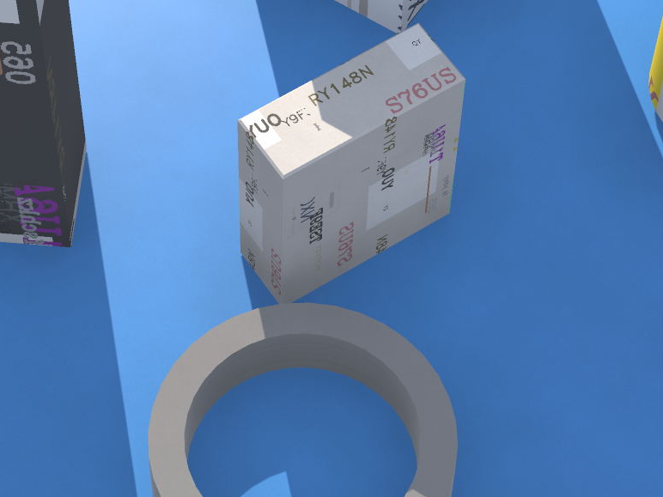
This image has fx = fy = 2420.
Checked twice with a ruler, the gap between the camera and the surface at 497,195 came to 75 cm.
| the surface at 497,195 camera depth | 75 cm |
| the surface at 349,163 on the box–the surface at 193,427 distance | 9.1 cm |
